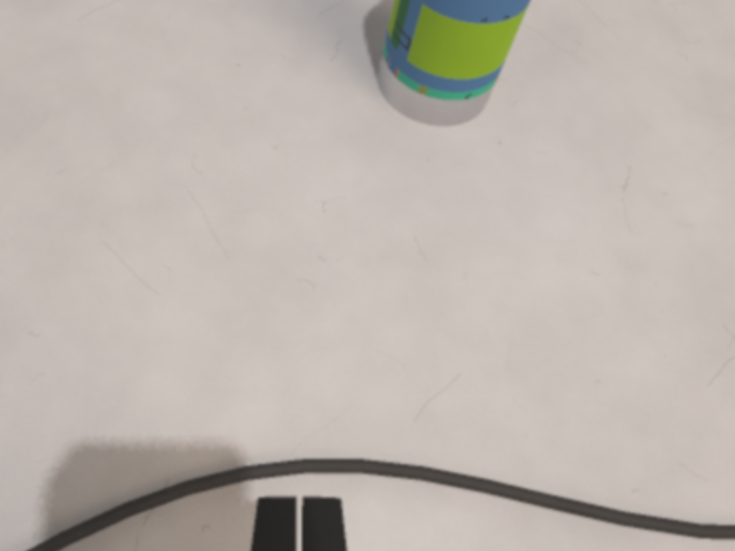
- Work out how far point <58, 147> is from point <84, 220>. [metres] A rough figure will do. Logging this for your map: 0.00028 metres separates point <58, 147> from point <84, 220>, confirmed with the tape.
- It looks closer to 0.04 metres, so I'd double-check that 0.00028 metres.
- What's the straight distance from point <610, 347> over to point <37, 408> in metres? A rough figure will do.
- about 0.19 metres
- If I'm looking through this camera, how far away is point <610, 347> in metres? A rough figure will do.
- about 0.27 metres
